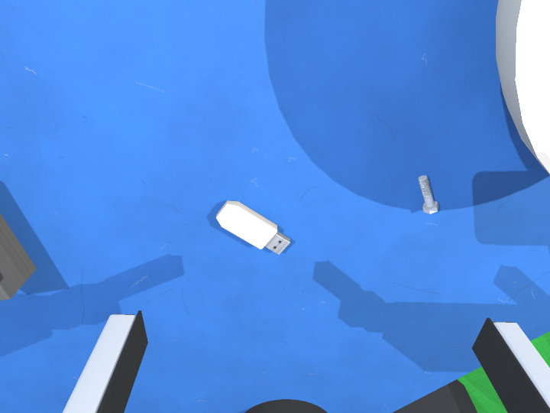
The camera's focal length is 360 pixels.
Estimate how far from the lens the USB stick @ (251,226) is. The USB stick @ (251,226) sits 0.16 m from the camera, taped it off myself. 0.16 m
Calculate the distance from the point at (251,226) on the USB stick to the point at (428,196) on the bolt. roughly 0.077 m
